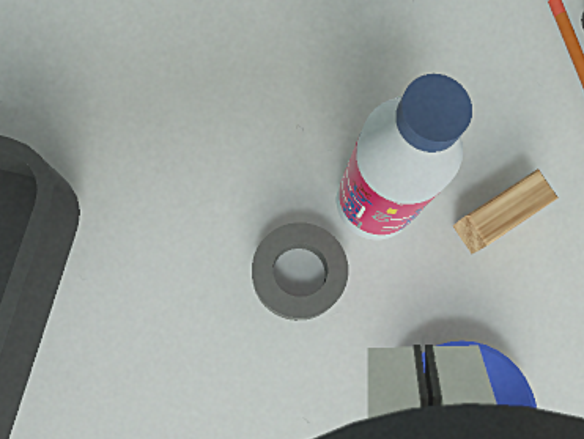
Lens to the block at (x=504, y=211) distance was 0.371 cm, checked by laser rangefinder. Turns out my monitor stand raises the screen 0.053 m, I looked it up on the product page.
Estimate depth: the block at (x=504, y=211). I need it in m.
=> About 0.371 m, going by the photo. Is 0.371 cm a typo?
